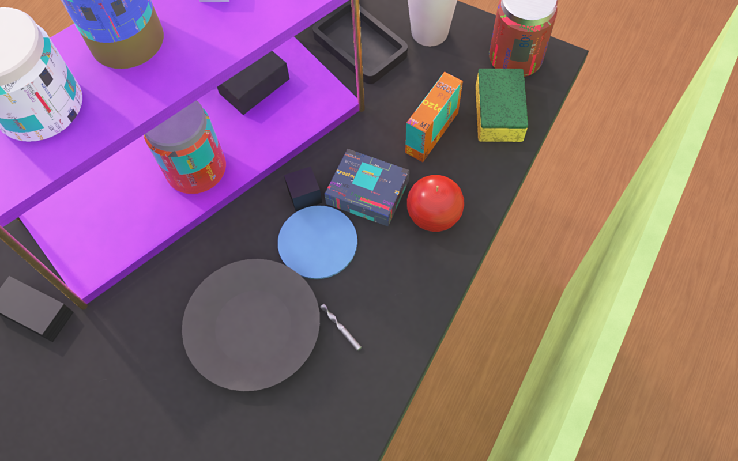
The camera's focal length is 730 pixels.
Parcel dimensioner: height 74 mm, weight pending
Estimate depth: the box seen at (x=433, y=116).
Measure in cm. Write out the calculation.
Physical size ~ 11.2 cm
Opposite edges: (406, 153), (459, 79)
Size in the image = sqrt((459 - 406)**2 + (153 - 79)**2) = 91 px
Depth = focal length * physical size / size in the image = 730 * 11.2 / 91 = 89.8 cm
